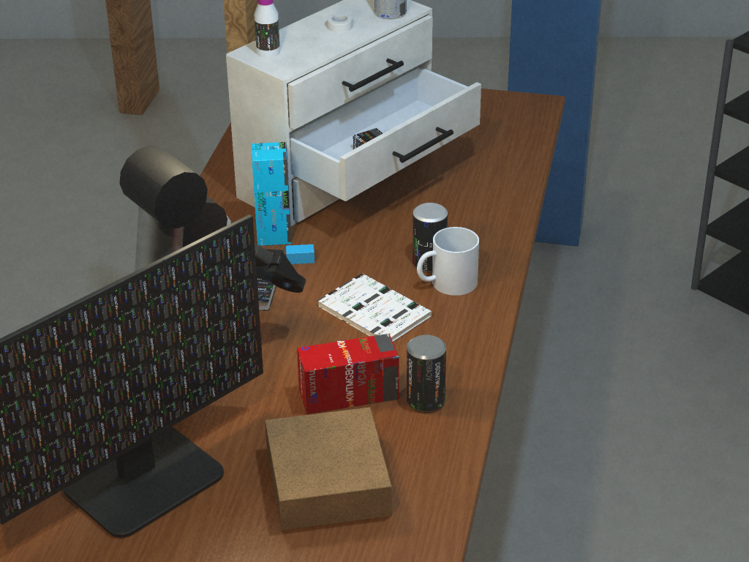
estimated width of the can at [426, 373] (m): 0.06
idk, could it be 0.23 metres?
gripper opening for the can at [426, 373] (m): 0.06
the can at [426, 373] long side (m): 0.13
